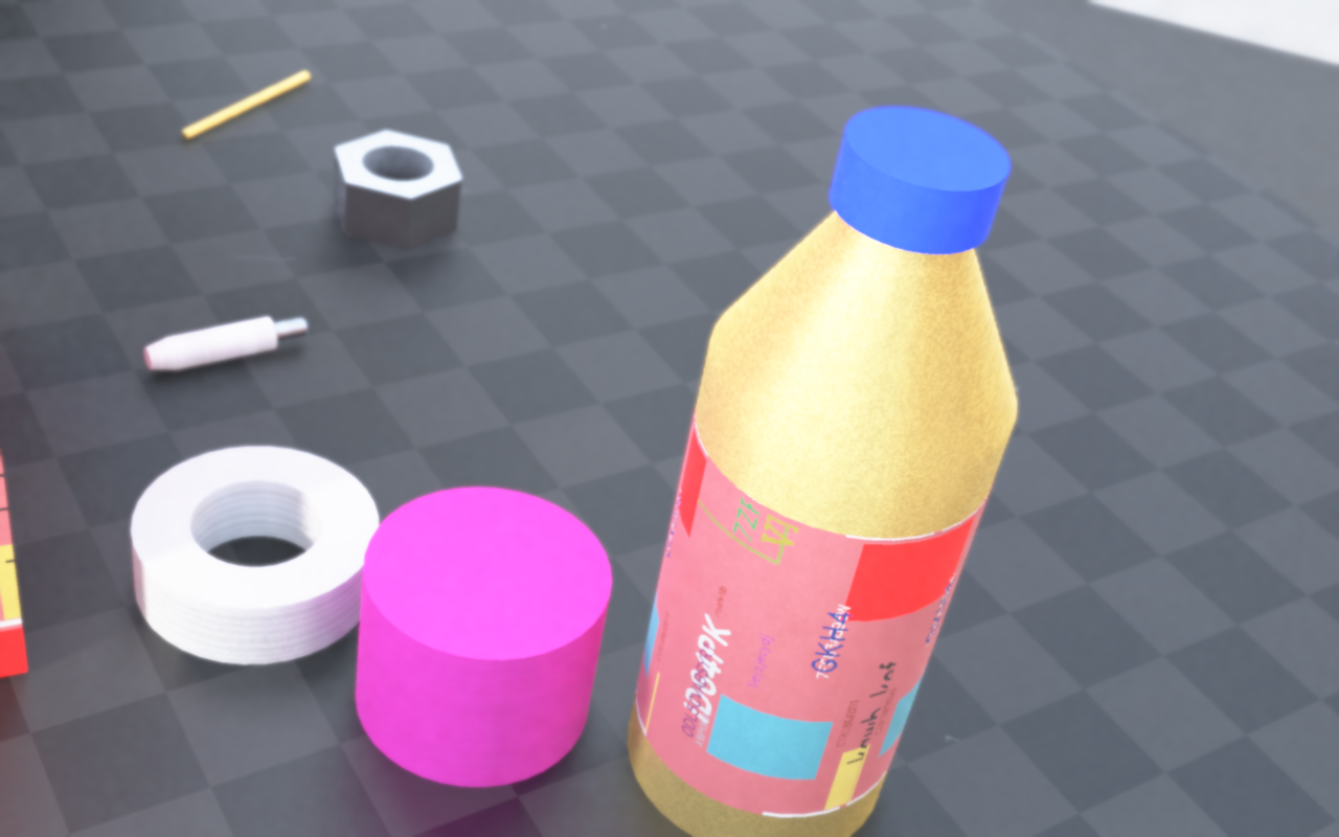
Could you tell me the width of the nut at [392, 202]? Around 4.1 cm.
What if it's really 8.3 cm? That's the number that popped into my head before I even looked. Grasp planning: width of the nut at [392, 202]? Around 4.1 cm.
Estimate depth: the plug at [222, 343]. Around 47.2 cm.
